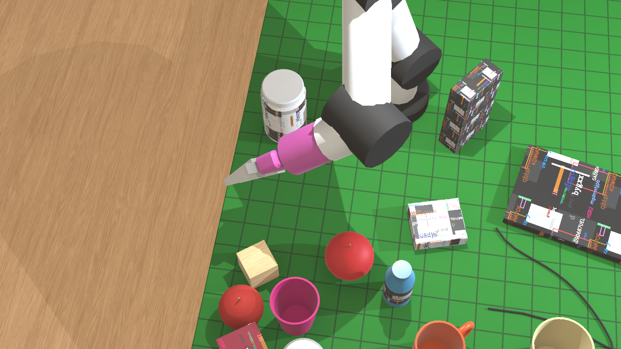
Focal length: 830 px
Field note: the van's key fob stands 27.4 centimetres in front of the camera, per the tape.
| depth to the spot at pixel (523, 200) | 141 centimetres |
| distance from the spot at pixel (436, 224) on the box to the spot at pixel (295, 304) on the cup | 27 centimetres |
